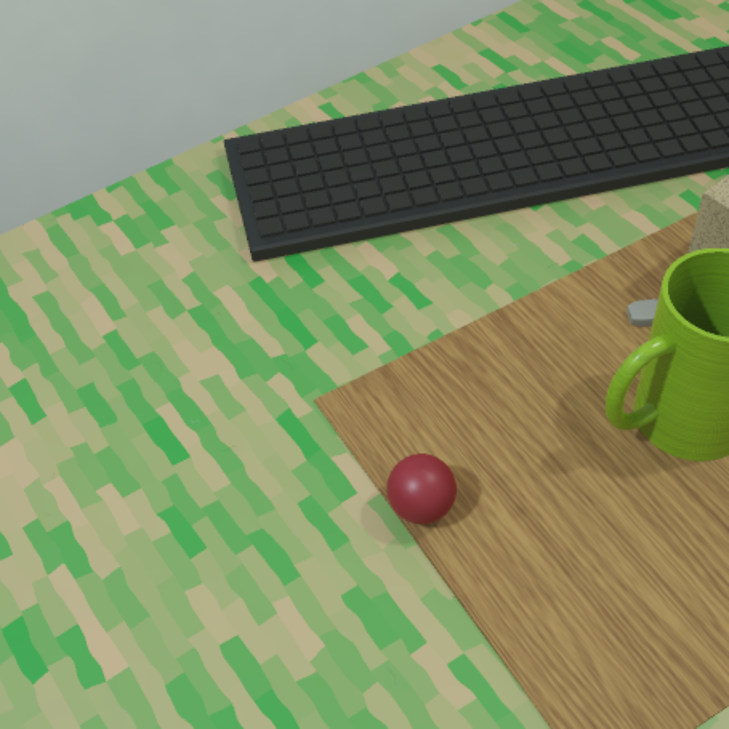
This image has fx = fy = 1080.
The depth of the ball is 59 cm.
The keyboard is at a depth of 81 cm.
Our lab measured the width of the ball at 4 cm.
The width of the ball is 4 cm.
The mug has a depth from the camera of 61 cm.
